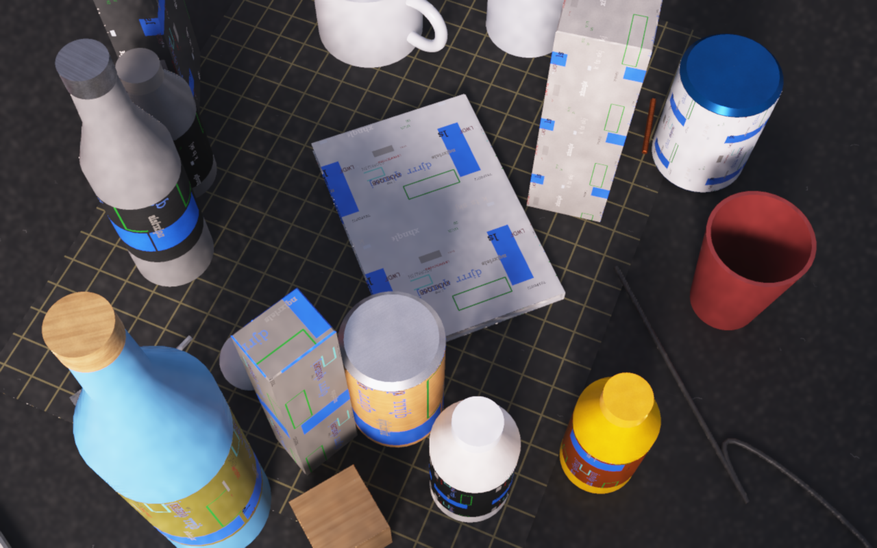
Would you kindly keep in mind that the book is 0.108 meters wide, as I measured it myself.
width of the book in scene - 0.108 meters
